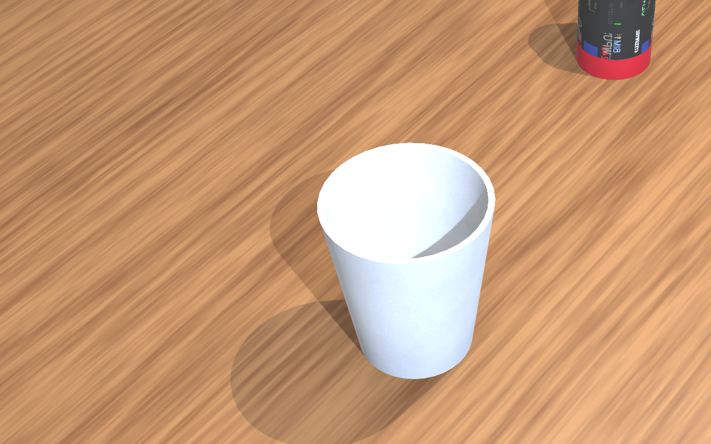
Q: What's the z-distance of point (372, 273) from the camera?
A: 23.9 inches.
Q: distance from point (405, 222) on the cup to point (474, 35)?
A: 9 inches.
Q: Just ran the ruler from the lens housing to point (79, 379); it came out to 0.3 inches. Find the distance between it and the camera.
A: Roughly 26.9 inches. The 0.3 inches figure must have the wrong number or unit.
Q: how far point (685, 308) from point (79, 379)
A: 12 inches.
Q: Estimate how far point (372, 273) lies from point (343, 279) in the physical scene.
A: 1.2 inches.
